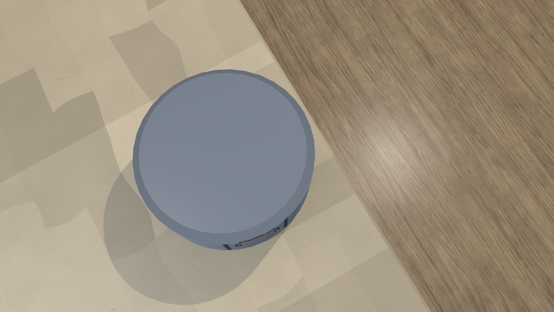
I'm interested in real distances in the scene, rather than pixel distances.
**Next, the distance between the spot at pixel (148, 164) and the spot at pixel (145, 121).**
The straight-line distance between the spot at pixel (148, 164) and the spot at pixel (145, 121) is 22 mm.

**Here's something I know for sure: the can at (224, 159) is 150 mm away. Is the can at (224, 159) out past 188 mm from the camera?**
no

